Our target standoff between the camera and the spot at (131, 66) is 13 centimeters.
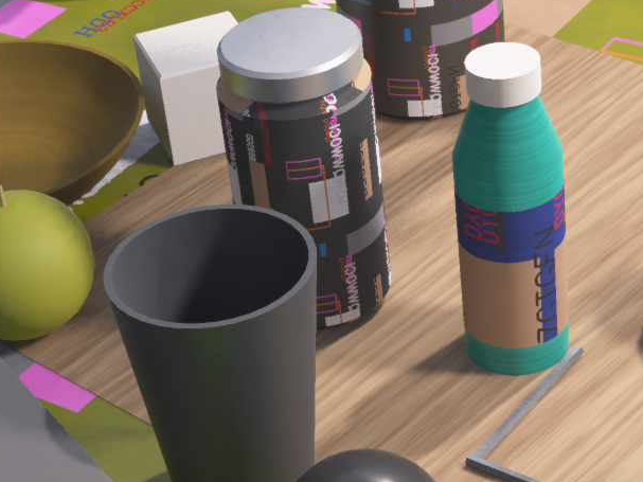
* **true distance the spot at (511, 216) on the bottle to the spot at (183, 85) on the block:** 25.3 centimeters
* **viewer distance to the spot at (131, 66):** 108 centimeters
